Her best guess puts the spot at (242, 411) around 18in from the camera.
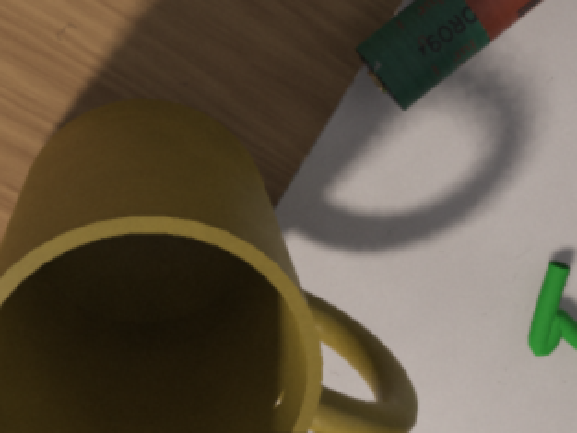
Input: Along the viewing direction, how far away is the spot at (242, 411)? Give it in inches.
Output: 8.6
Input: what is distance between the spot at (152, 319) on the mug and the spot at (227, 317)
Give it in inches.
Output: 1
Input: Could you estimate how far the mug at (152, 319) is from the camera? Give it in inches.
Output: 10.9
